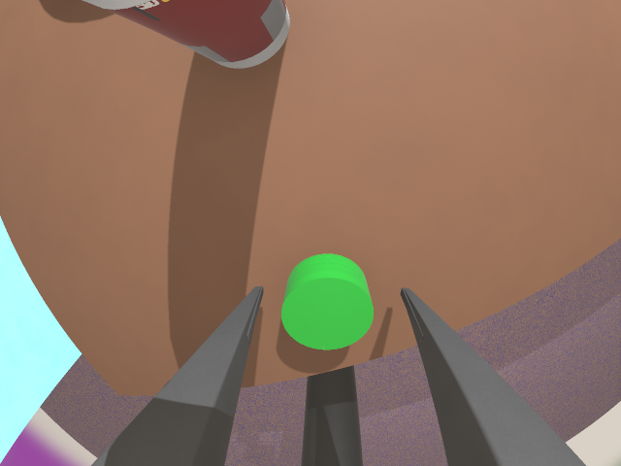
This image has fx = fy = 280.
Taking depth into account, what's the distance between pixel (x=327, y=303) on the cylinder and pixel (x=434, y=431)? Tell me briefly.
Straight line: 201.3 cm.

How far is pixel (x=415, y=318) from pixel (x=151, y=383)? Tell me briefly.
It comes to 22.5 cm.

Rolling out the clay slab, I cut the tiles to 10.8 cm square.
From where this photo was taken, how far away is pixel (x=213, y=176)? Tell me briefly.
13 cm from the camera.

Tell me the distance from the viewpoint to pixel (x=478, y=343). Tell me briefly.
Around 112.5 cm.

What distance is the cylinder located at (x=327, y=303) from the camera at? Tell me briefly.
12.6 cm or so.

